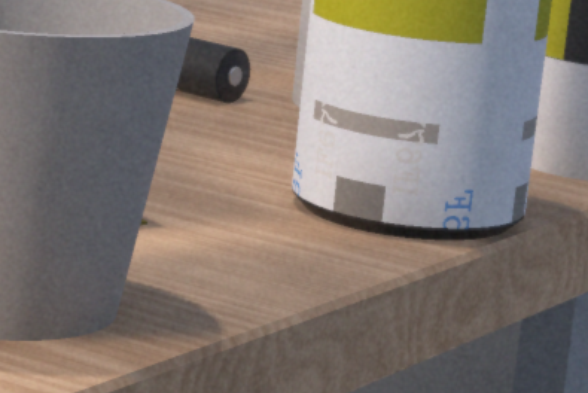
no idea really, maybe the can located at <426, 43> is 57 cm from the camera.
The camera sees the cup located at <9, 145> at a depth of 59.2 cm.
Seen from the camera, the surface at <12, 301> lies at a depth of 60.9 cm.
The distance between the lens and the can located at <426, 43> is 73.5 cm.
